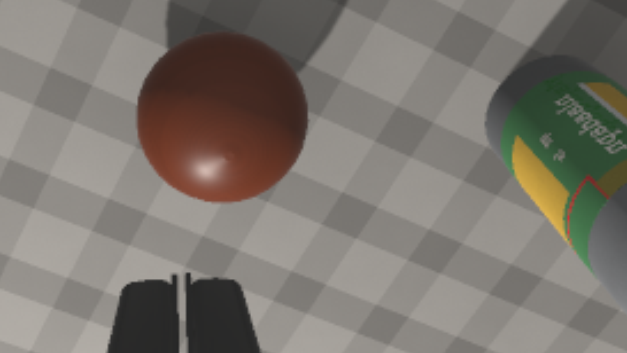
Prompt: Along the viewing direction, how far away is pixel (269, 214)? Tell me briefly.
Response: Close to 12.1 inches.

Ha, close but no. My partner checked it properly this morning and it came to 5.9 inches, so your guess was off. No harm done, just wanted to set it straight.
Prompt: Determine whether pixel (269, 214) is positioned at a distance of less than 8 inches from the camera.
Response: Yep.

